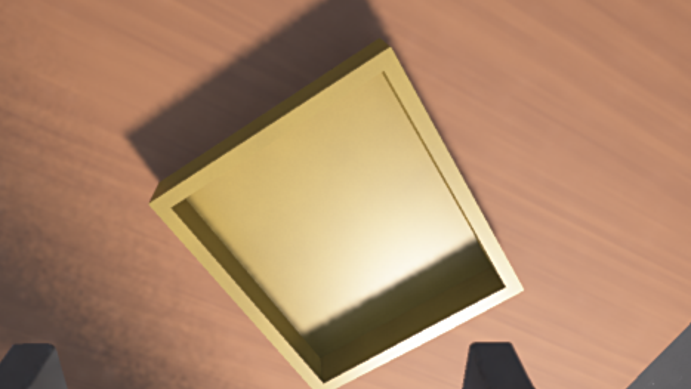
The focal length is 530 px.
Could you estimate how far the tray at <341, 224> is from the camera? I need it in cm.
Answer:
23.6 centimeters.
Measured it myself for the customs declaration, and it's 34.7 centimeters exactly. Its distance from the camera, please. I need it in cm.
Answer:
34.7 centimeters.
